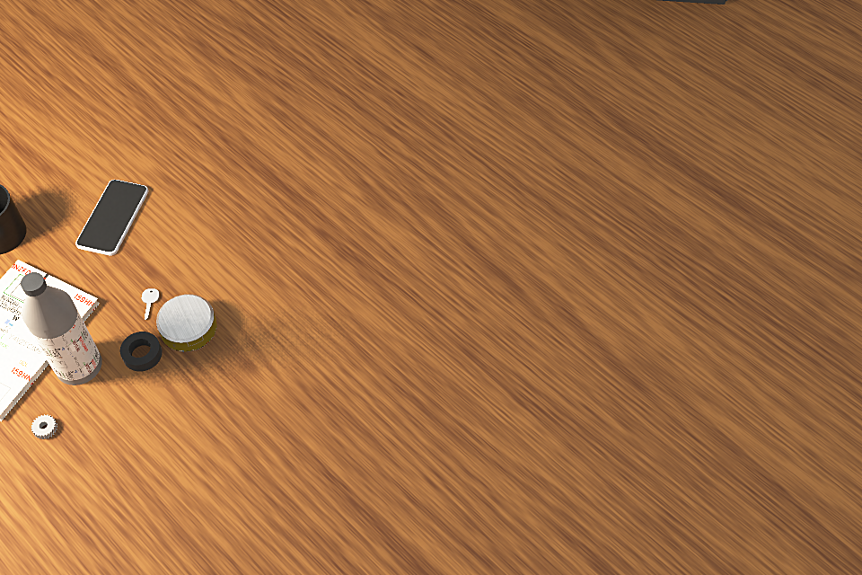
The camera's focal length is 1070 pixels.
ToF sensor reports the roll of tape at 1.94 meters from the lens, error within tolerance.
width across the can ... 0.1 meters
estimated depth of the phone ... 2.14 meters
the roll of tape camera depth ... 1.94 meters
